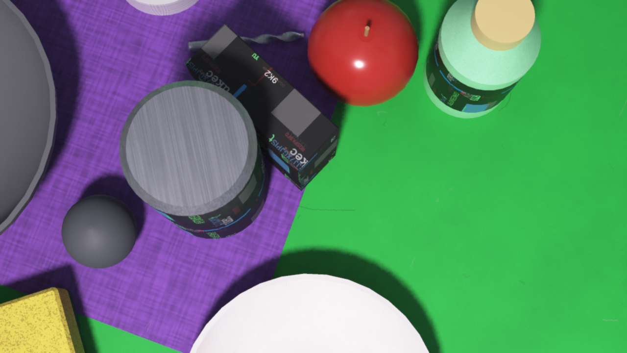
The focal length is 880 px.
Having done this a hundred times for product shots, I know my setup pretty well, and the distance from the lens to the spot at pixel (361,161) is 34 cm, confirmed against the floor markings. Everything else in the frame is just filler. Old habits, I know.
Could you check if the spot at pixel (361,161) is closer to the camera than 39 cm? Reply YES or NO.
YES
